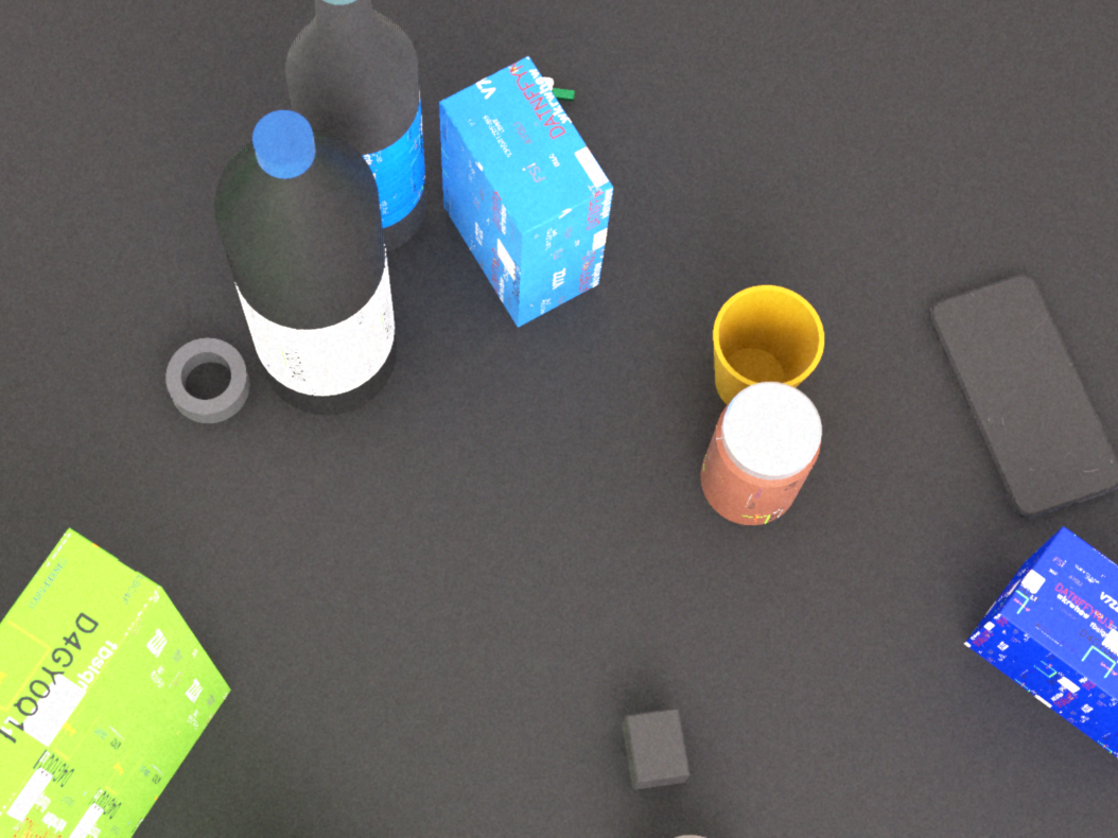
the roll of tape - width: 0.05m
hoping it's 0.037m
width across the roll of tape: 0.05m
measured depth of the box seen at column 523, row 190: 1.15m
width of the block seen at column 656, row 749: 0.034m
